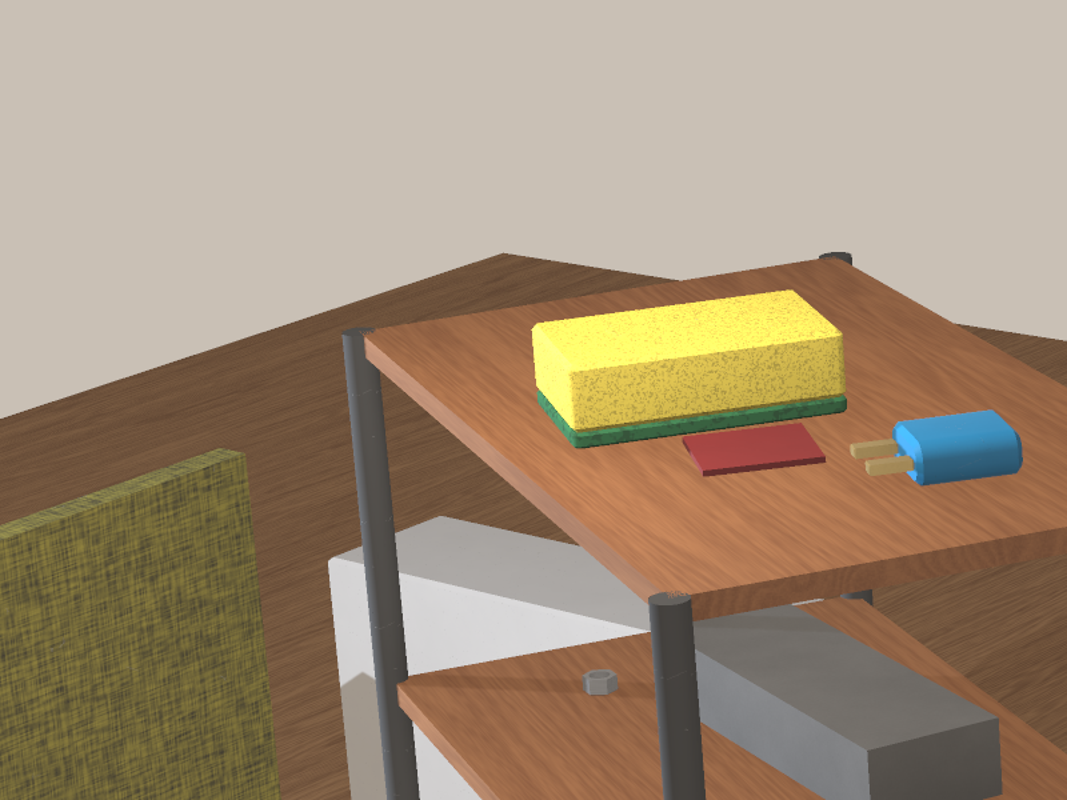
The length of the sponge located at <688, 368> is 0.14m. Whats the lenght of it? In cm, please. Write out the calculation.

True span ≈ 14.0 cm (your figure)
No estimate is needed, so the answer is 14.0 cm.
